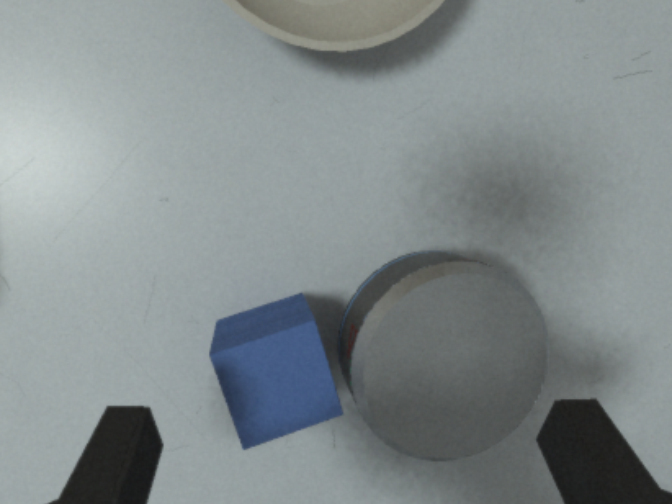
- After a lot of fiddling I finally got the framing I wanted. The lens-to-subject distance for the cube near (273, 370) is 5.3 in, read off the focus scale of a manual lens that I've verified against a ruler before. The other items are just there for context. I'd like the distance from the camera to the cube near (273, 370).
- 5.3 in
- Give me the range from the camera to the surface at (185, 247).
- 6.1 in
